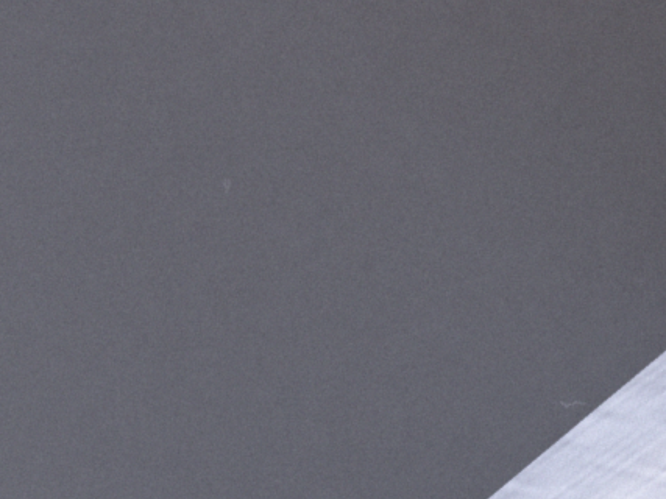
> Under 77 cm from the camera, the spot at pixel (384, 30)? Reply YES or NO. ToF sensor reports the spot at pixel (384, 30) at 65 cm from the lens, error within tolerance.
YES
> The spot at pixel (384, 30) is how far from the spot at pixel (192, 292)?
2.7 cm
